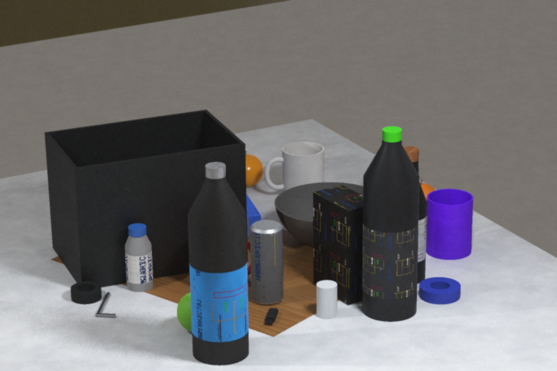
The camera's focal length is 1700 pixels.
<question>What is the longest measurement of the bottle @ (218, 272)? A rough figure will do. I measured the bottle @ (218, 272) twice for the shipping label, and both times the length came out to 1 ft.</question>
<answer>1 ft.</answer>
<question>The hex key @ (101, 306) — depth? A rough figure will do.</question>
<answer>9 ft.</answer>
